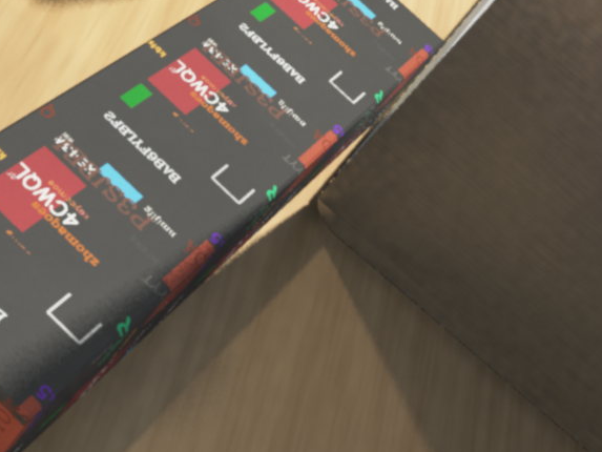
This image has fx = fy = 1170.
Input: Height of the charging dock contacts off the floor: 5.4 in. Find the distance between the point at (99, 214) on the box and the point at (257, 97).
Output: 2.5 in.
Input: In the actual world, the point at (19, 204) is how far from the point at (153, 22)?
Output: 5.2 in.
